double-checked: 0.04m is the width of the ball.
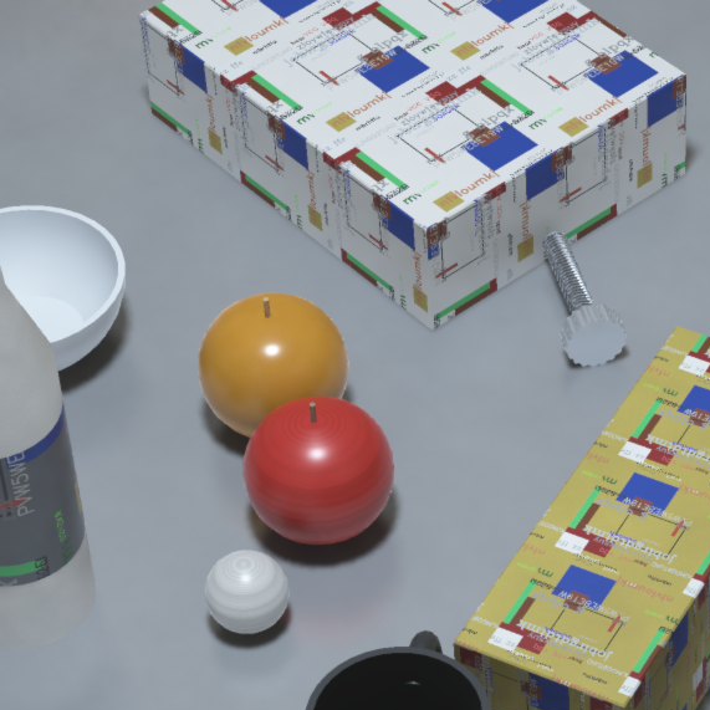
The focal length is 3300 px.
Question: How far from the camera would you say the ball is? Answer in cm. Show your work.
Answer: Real span = 4.0 cm, as given
Endpoints: (211, 610), (284, 573)
Apparent span = √((284 − 211)² + (610 − 573)²) = 82 px
Depth = focal length × real span / apparent span = 3300 × 4.0 / 82 = 161.0 cm
